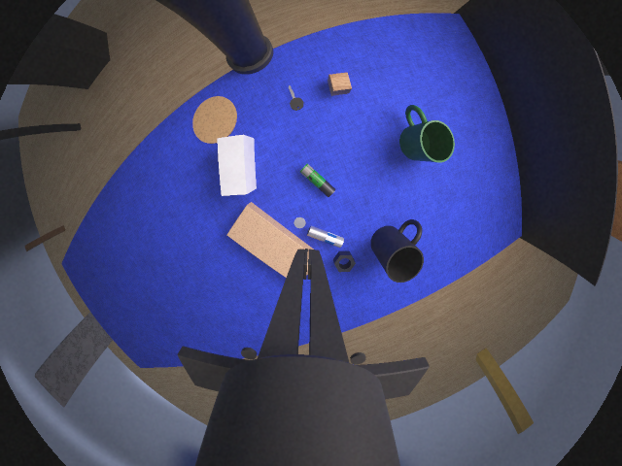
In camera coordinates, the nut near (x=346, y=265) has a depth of 0.43 metres.
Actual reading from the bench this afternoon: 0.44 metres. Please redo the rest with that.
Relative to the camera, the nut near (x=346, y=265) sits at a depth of 0.44 metres.
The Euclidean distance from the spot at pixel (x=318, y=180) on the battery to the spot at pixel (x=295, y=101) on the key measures 0.16 metres.
